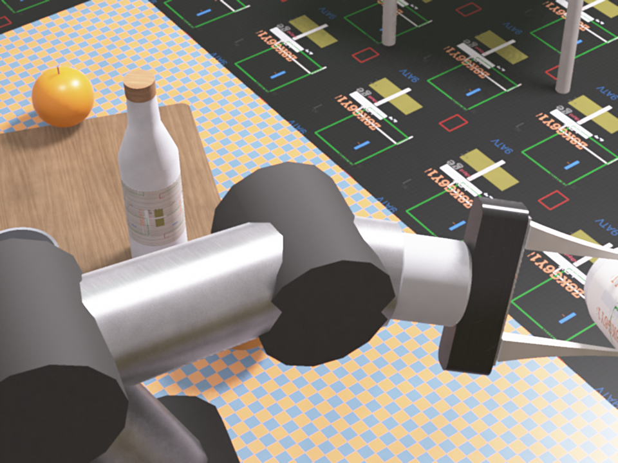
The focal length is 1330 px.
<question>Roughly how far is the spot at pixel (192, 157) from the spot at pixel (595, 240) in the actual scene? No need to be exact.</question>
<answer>104cm</answer>
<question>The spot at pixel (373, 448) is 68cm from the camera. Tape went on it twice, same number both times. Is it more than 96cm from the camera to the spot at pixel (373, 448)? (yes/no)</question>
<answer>no</answer>
